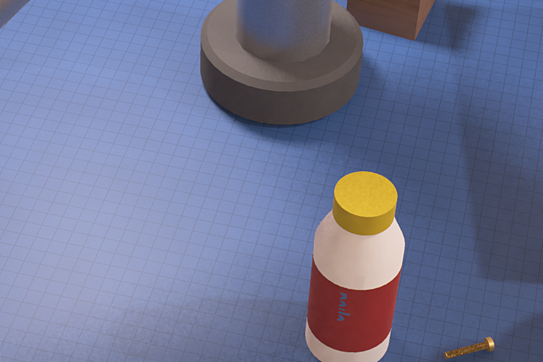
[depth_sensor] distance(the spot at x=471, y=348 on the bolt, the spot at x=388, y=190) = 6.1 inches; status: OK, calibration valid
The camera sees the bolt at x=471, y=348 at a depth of 37.3 inches.
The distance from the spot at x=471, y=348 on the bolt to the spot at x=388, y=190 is 6.1 inches.
